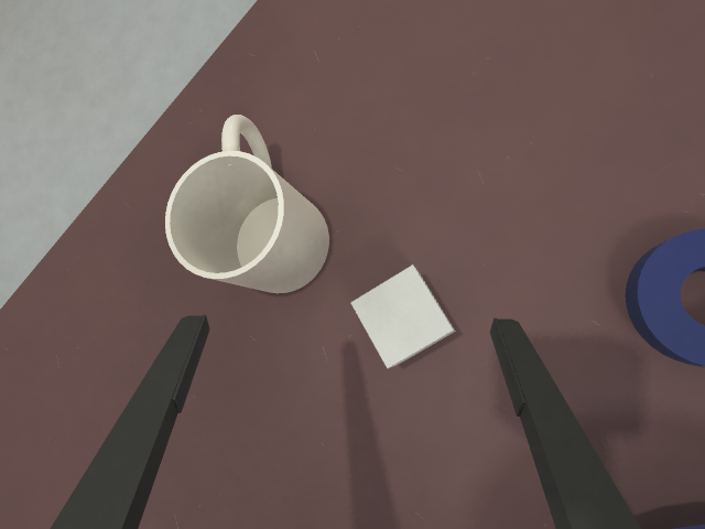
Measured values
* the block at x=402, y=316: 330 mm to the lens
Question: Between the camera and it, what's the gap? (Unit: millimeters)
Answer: 330 mm

